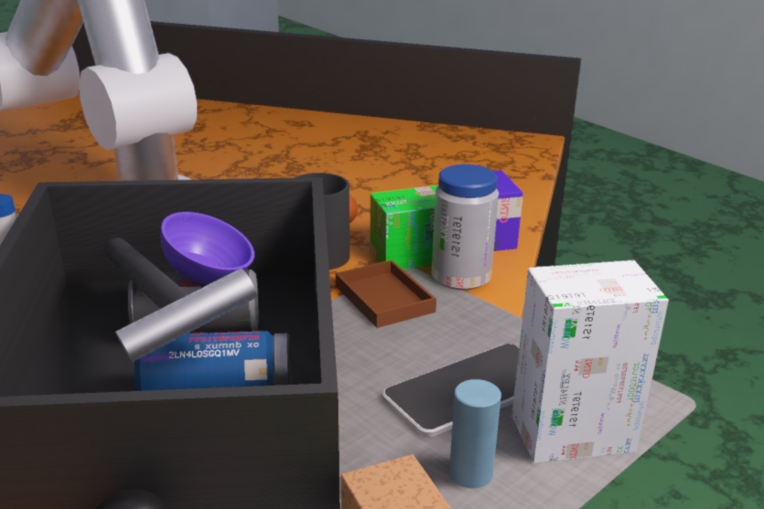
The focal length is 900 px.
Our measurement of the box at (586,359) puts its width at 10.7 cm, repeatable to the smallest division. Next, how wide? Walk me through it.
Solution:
True size ≈ 10.7 cm (from the question)
So the width is 10.7 cm.
